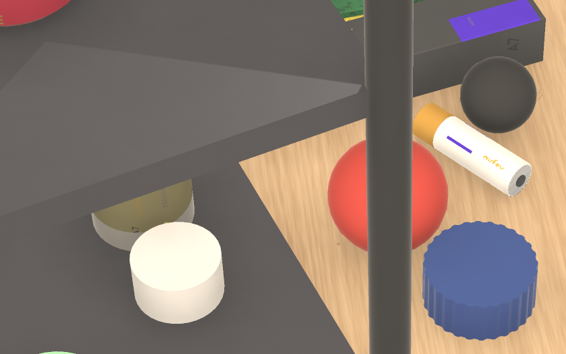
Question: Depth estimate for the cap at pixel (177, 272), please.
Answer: Around 40 inches

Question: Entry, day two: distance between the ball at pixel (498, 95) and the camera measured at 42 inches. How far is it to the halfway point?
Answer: 21 inches

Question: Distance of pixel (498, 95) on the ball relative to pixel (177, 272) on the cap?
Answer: Around 8.1 inches

